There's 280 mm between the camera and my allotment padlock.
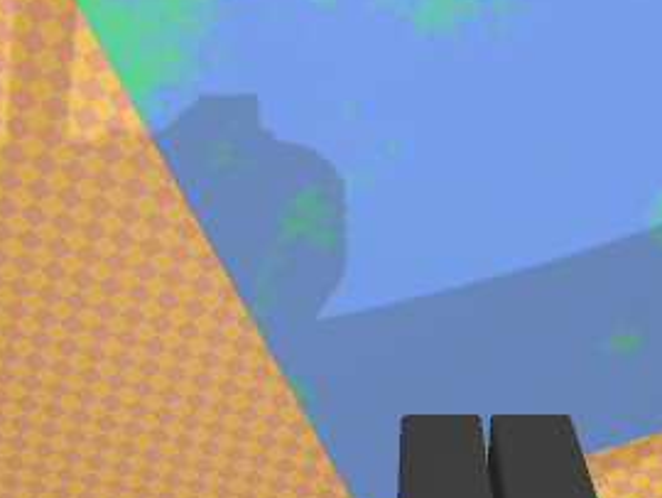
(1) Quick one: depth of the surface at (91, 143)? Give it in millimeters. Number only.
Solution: 380
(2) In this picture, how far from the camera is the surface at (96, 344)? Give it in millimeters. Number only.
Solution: 429
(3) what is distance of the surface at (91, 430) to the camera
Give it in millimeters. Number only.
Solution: 454
